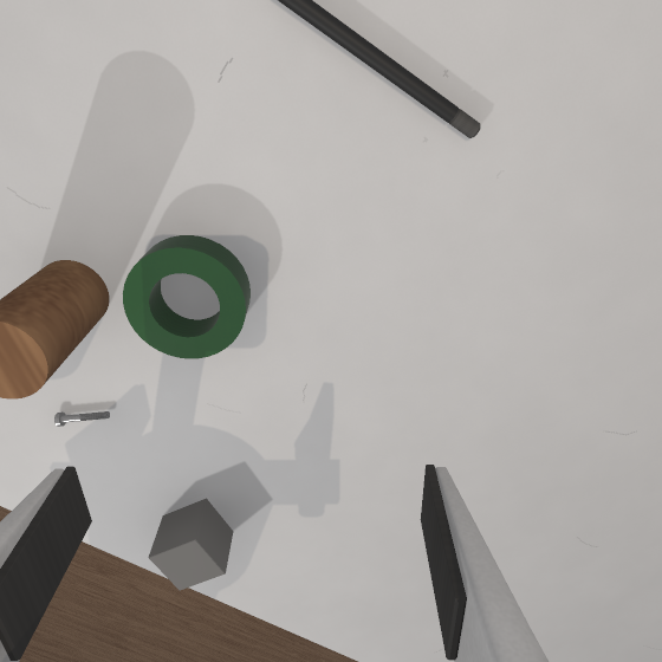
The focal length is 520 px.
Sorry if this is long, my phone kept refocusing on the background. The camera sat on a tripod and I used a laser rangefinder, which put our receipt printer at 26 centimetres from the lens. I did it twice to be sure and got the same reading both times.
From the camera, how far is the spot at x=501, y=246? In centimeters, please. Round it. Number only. 25
